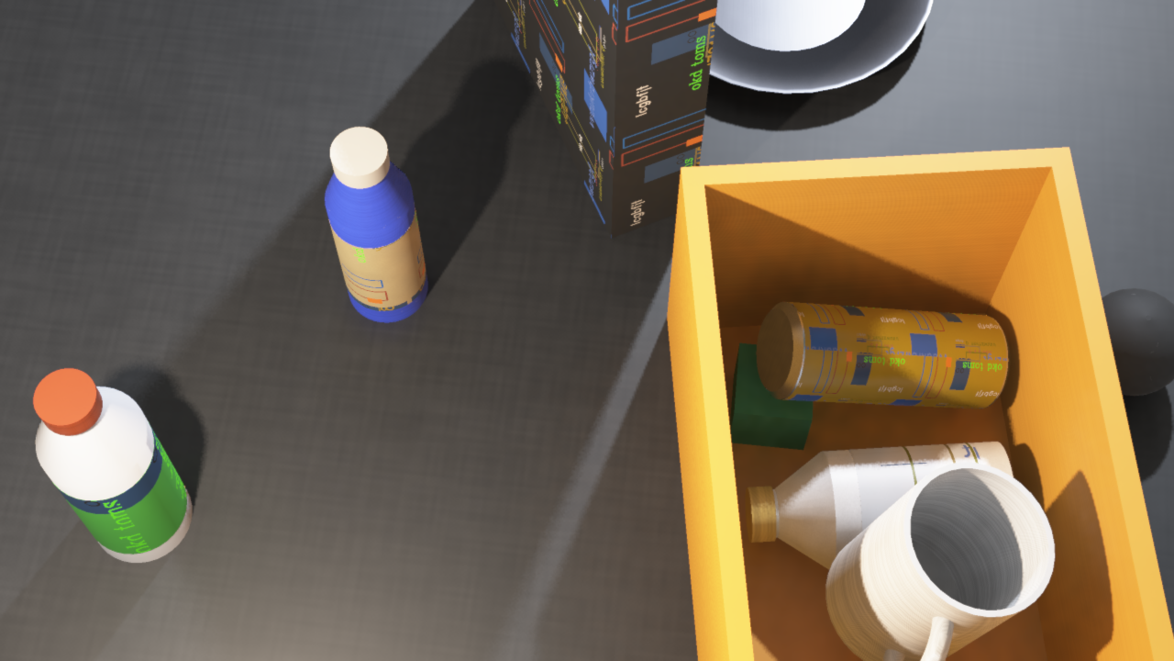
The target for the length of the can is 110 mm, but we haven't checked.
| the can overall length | 141 mm |
